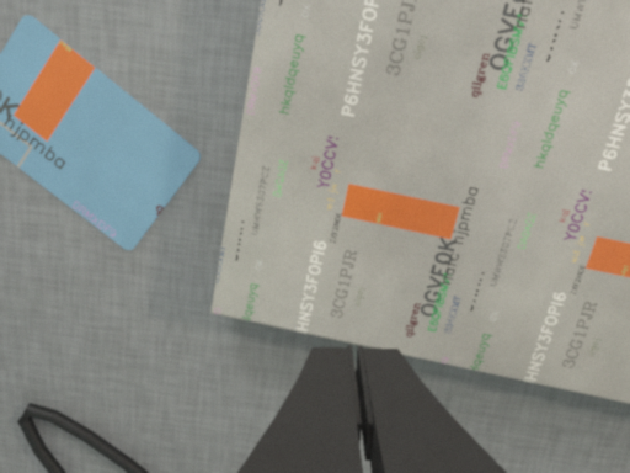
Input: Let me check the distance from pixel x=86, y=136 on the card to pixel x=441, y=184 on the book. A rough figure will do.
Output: A string stretched from pixel x=86, y=136 on the card to pixel x=441, y=184 on the book would measure 0.14 metres.
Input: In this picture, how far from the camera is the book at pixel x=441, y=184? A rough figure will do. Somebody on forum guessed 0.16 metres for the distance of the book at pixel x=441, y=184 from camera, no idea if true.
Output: The distance from the camera to the book at pixel x=441, y=184 is 0.17 metres.
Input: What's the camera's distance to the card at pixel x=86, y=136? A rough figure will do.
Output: Along the camera's viewing axis, the card at pixel x=86, y=136 is 0.2 metres out.
